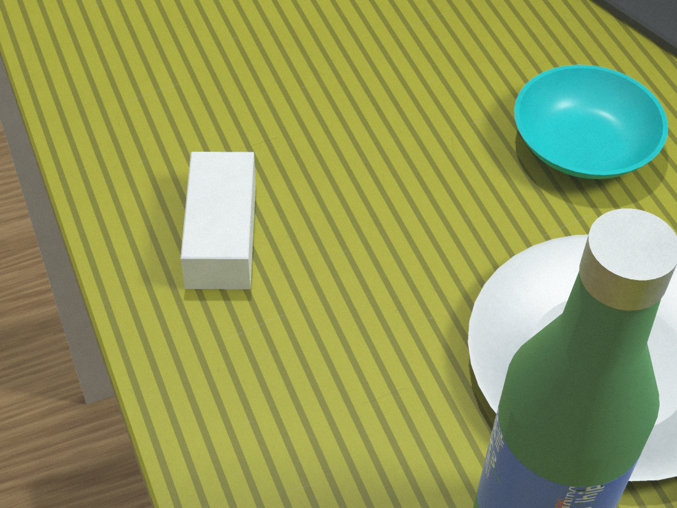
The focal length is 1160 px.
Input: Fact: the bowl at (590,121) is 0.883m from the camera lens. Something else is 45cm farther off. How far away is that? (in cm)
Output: 133.3cm
